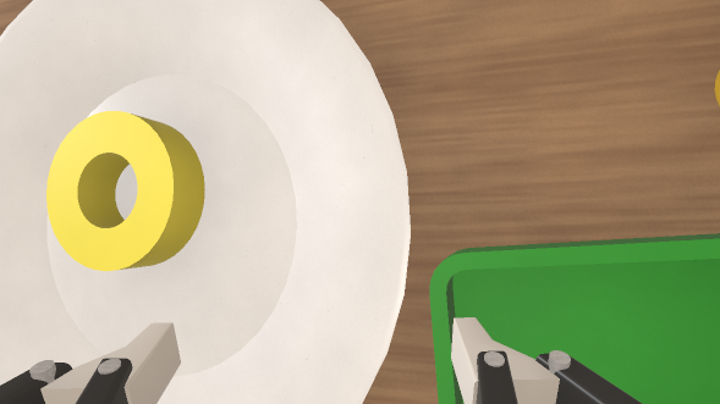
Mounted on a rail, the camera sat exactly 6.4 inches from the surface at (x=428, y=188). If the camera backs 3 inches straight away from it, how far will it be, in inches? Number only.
9.4
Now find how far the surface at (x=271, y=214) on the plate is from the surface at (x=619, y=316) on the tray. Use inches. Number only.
5.2
